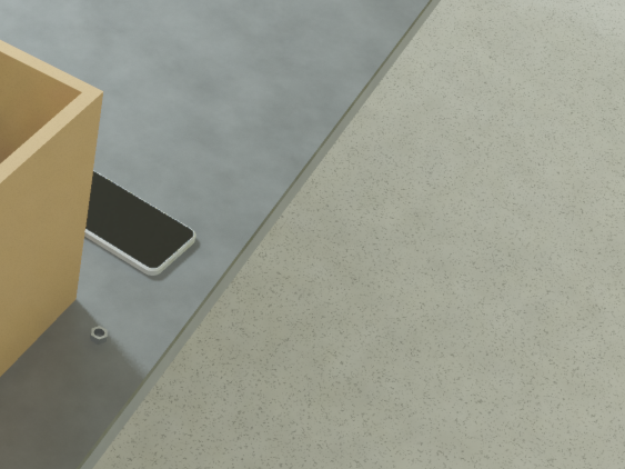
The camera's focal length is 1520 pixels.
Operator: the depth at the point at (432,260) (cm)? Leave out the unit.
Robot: 232.7
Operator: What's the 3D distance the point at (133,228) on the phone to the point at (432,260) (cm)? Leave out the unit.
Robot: 106.7
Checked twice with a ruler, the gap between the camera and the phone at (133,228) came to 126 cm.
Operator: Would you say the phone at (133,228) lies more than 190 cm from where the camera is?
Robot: no
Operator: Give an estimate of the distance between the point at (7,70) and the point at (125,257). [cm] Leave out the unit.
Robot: 21.9
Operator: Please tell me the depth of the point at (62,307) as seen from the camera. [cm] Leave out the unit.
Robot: 118.1
